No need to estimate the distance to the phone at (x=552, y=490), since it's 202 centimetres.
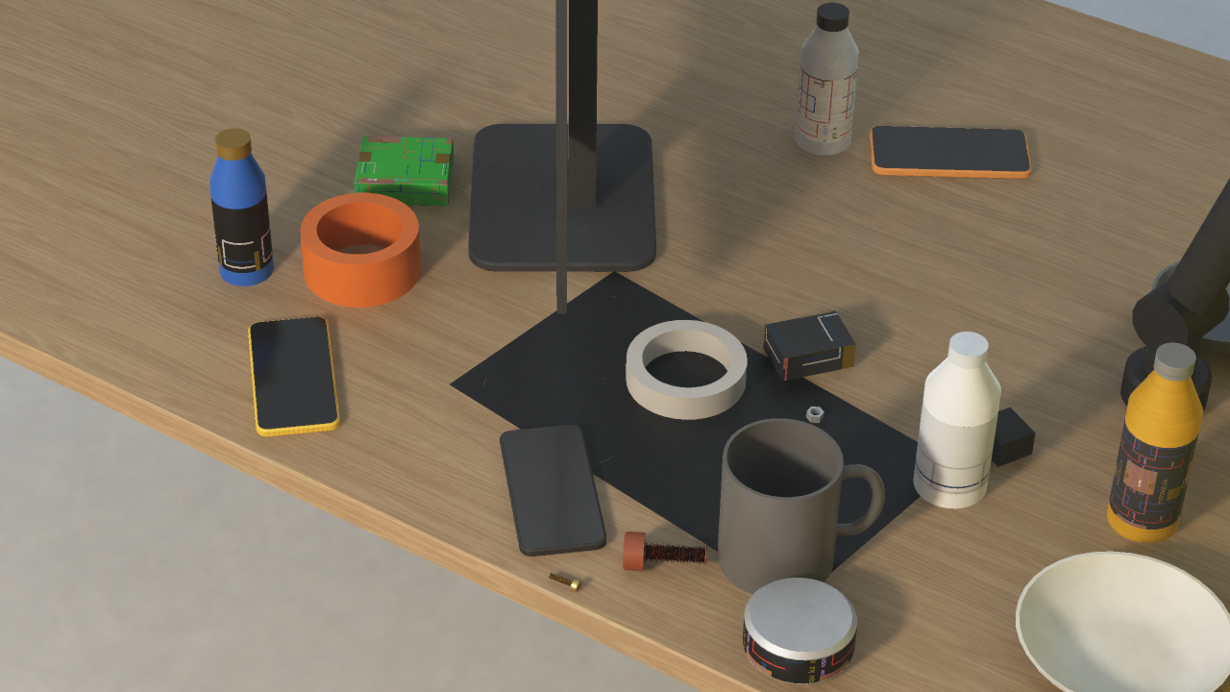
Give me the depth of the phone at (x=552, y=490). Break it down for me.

Depth: about 202.0 cm (as stated)
So the depth is 202.0 cm.
